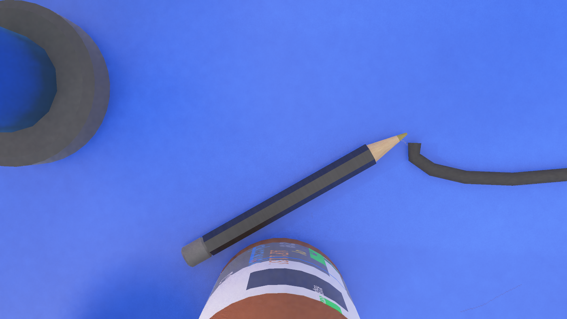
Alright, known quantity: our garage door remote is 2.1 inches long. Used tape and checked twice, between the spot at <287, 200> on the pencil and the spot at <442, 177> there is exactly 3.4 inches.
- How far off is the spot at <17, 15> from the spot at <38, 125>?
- Straight line: 2.2 inches.
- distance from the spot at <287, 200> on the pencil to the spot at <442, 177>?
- 3.4 inches
